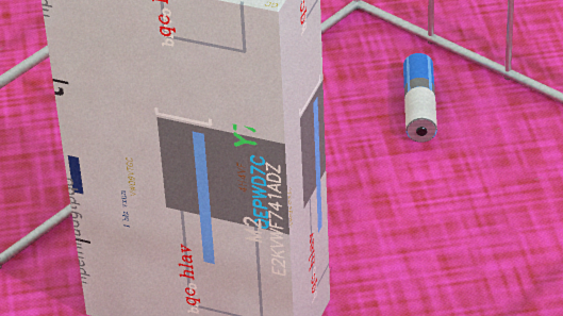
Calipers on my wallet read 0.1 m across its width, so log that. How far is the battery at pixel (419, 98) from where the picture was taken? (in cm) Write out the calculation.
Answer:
Physical span: about 1.4 cm
Endpoints: (404, 98), (434, 97)
Apparent span = sqrt((434 - 404)^2 + (98 - 97)^2) = 30 px
Focal length: about 2040 px
Distance = focal length * physical span / apparent span = 2040 * 1.4 / 30 = 95.2 cm
